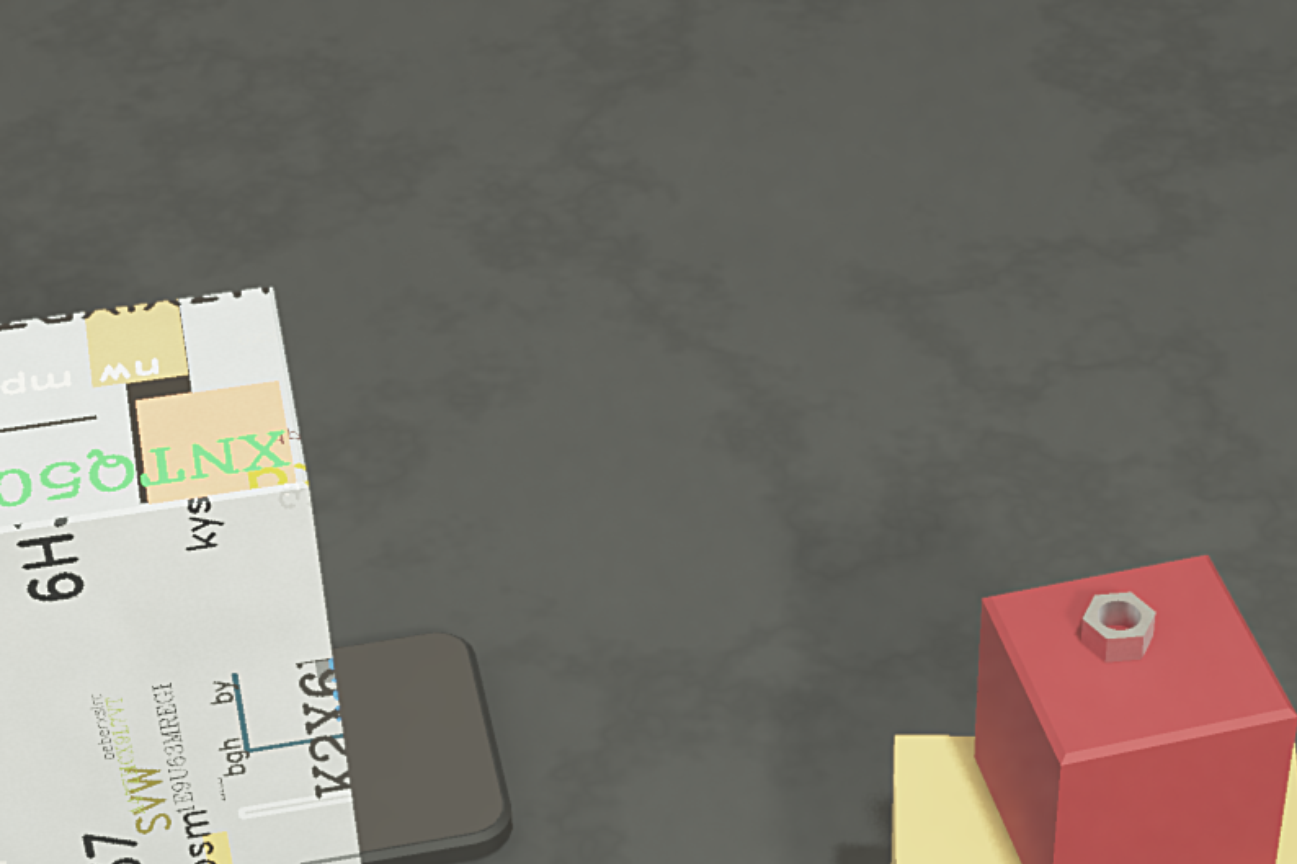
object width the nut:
14 millimeters
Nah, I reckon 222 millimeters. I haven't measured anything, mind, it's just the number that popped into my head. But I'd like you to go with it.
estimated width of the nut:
14 millimeters
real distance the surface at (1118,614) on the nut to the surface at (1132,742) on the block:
33 millimeters
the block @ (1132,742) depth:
627 millimeters
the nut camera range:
648 millimeters
